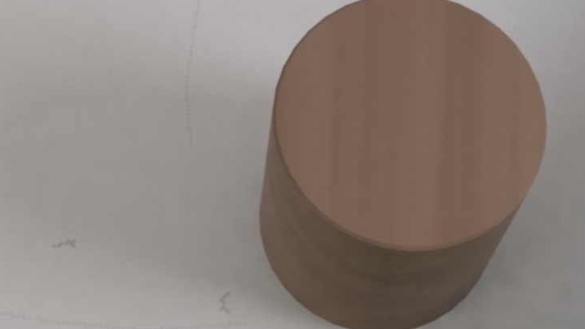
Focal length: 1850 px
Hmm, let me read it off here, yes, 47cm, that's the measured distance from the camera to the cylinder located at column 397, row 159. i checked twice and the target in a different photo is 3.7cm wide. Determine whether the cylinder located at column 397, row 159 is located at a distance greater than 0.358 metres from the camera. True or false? True.
